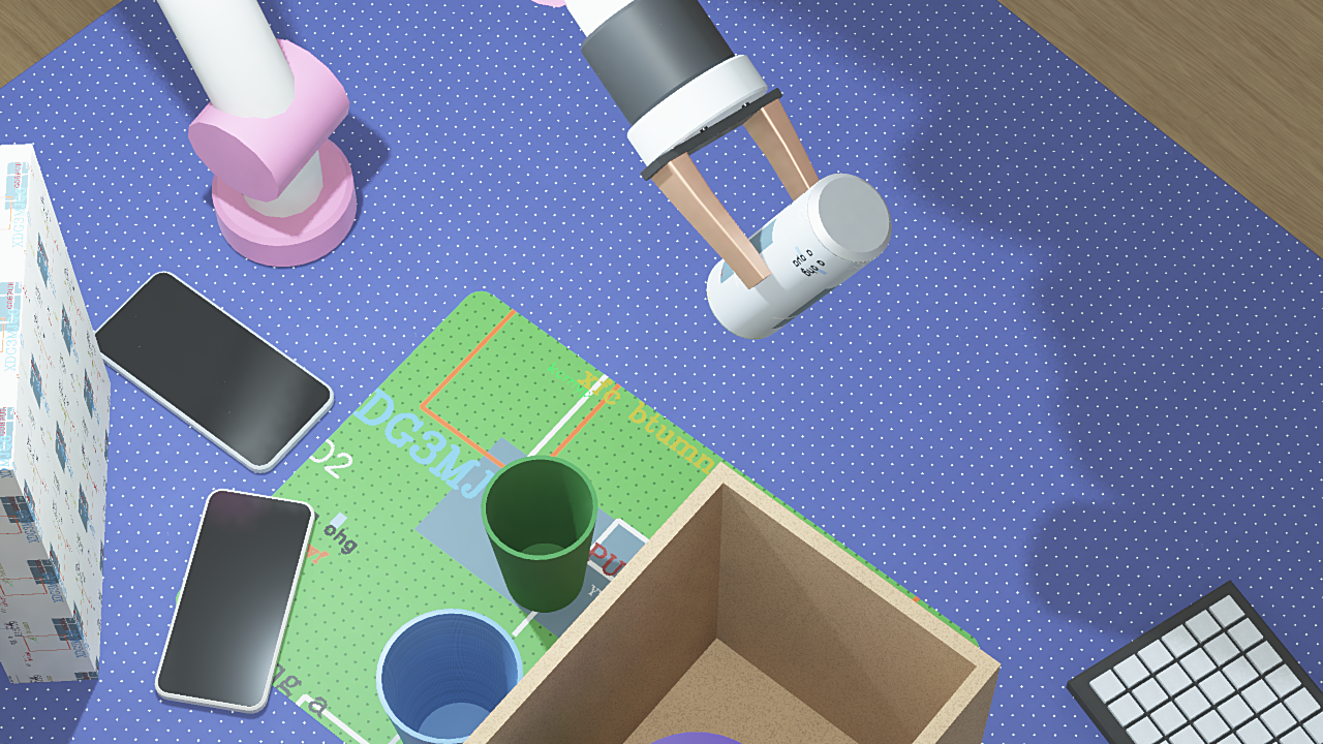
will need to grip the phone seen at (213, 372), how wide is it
Roughly 0.08 meters.

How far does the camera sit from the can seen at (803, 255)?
About 1.66 meters from the camera.

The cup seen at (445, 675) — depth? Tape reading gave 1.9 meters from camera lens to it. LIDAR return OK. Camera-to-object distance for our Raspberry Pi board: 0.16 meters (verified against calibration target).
According to the information above, 1.9 meters.

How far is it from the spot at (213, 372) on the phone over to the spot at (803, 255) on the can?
I get 0.52 meters.

